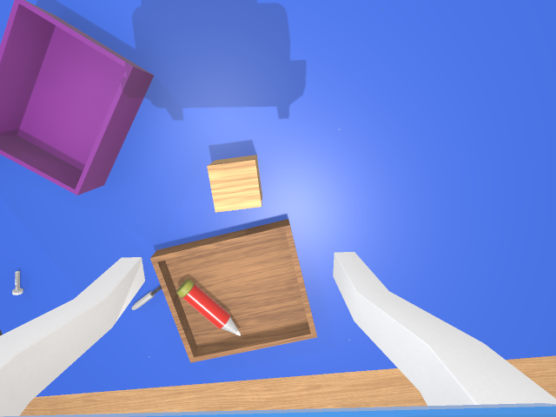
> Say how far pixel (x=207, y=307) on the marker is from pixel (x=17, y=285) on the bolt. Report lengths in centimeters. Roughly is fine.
21 centimeters or so.
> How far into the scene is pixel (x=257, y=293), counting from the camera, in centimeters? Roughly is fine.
I'd say 33 centimeters.
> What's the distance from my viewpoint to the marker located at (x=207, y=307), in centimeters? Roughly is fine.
Its depth is about 31 centimeters.
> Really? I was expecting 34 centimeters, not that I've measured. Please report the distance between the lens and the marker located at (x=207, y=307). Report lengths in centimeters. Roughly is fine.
About 31 centimeters from the camera.
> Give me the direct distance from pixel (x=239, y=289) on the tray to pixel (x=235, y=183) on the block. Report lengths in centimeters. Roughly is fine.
My estimate is 13 centimeters.
